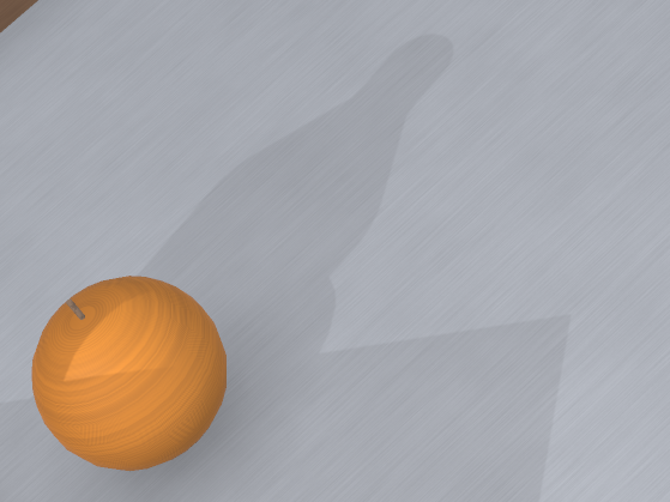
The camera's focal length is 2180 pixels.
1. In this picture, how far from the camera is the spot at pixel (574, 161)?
Estimated at 88.9 centimetres.
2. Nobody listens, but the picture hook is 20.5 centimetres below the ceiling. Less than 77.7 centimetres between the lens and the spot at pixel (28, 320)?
No
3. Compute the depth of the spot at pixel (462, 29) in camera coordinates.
98.3 centimetres, roughly.
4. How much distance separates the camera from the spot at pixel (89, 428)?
I'd estimate 84.3 centimetres.
